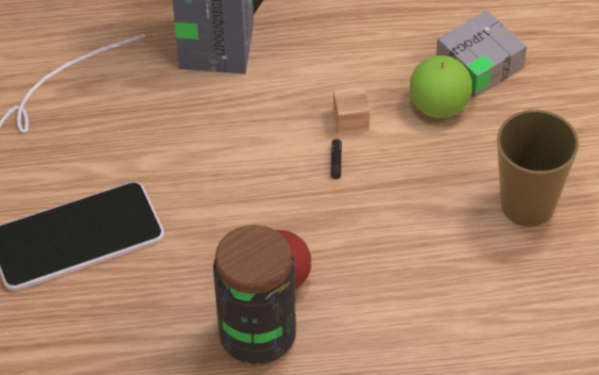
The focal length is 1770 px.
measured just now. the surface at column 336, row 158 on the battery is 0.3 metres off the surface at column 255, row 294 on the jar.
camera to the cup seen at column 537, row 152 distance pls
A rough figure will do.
1.9 metres.
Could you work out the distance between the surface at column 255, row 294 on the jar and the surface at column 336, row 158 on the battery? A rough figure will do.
0.3 metres.
